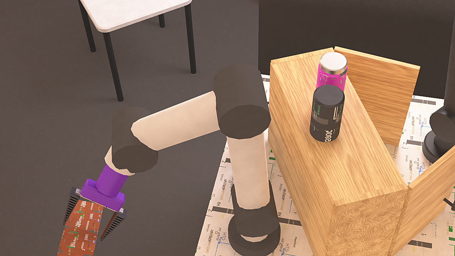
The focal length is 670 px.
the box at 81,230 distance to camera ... 1.52 meters.
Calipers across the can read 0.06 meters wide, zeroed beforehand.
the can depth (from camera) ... 1.29 meters.
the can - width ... 0.06 meters.
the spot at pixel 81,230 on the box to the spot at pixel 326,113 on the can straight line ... 0.57 meters.
